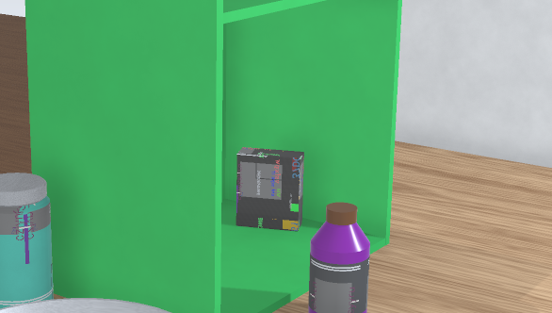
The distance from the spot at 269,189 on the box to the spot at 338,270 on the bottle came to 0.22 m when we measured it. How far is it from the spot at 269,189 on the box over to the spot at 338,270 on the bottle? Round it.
0.22 m
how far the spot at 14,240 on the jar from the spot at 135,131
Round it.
0.13 m
